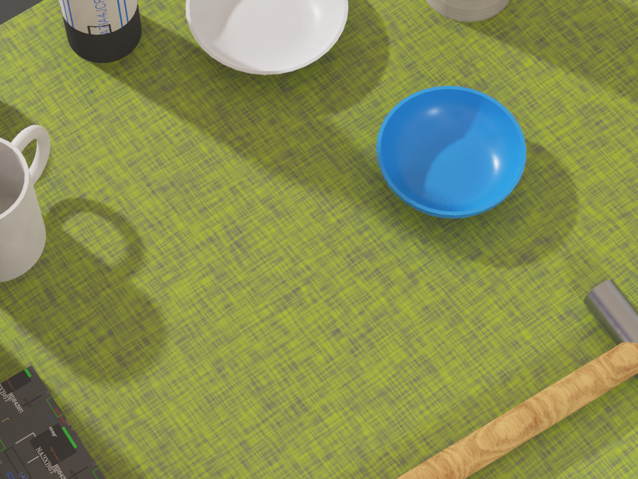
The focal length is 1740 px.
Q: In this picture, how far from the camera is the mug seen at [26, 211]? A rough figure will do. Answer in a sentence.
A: It's 1.2 metres away.
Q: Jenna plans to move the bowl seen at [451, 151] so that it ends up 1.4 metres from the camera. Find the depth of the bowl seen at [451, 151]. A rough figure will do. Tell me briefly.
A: Around 1.3 metres.
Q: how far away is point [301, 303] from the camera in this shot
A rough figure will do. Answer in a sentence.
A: That's 1.3 metres.
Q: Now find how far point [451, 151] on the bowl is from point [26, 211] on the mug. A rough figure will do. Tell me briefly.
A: ~0.3 metres
